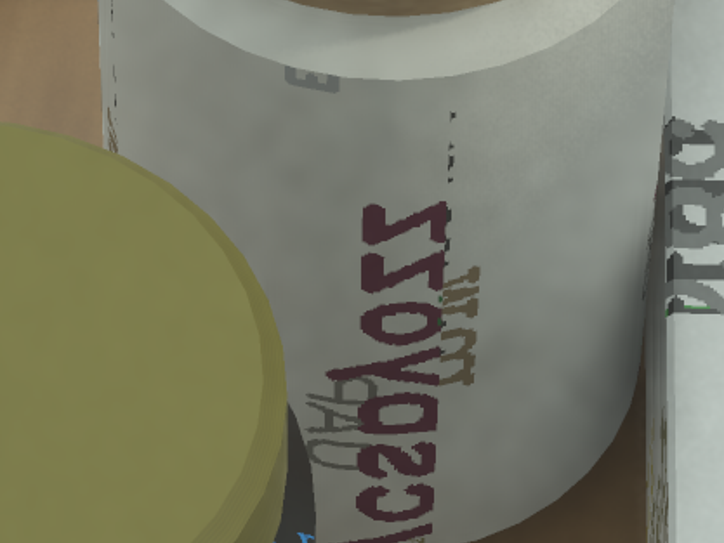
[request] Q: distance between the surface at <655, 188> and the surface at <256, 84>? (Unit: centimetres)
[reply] 6.6 cm
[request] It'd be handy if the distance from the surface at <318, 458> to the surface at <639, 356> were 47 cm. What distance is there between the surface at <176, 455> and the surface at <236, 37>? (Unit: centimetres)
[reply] 11.1 cm
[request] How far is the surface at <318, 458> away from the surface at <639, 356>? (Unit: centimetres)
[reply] 4.7 cm
